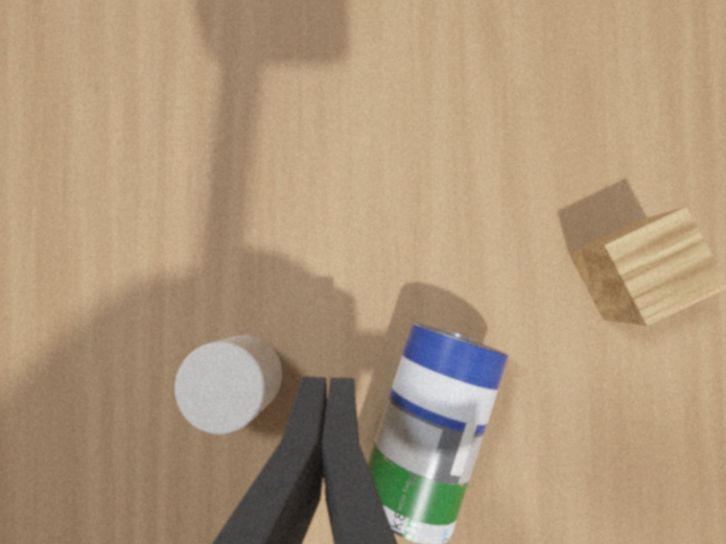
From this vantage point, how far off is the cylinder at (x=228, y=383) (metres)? That's 0.14 m.
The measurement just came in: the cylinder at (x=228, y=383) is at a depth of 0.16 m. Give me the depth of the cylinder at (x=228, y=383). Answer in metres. Depth: 0.16 m.
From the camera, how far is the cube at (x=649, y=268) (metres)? 0.15 m.
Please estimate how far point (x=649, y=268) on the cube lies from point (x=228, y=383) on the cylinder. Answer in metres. 0.15 m
